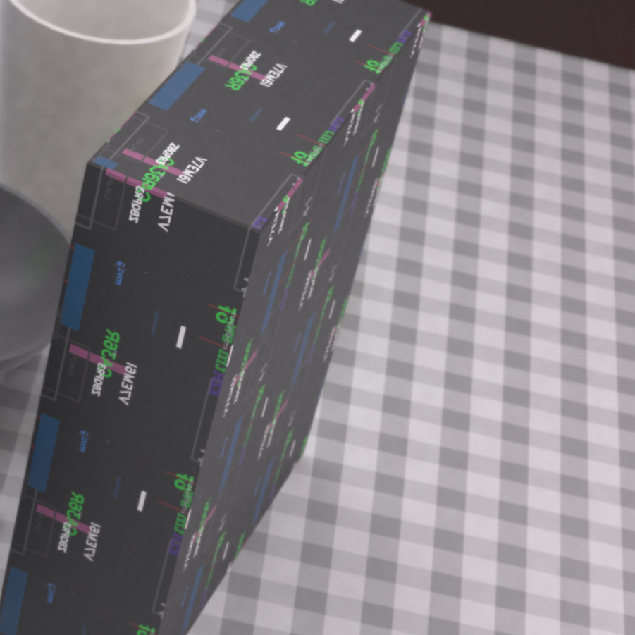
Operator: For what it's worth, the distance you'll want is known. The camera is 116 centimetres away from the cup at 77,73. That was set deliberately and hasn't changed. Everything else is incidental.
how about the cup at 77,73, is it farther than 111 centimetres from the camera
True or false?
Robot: true
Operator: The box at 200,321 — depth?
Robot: 87 centimetres
